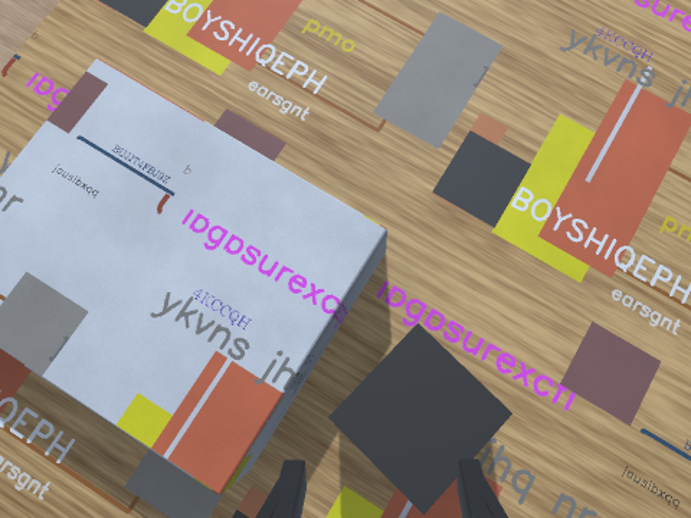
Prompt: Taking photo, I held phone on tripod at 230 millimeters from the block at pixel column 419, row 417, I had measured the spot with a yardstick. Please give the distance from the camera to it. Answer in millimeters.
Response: Using the given value, 230 millimeters.

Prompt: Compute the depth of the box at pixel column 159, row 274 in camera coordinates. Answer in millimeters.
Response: 255 millimeters.

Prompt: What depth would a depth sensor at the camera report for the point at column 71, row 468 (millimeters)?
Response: The depth is 292 millimeters.

